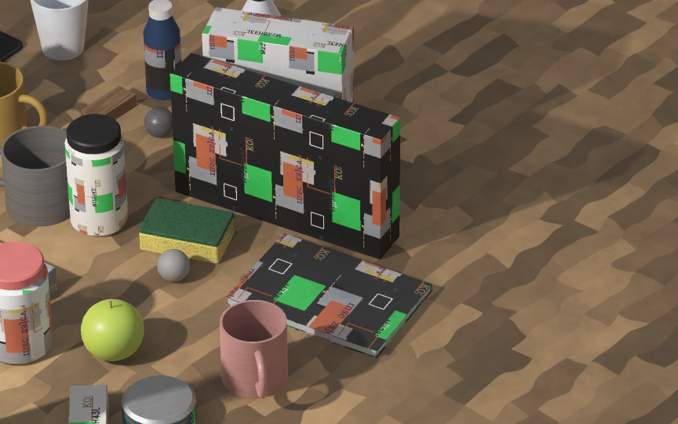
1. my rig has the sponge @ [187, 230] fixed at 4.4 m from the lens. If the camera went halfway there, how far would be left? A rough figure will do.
It works out to 2.2 m.
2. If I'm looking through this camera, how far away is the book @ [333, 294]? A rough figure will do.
The range from the camera to the book @ [333, 294] is 4.3 m.
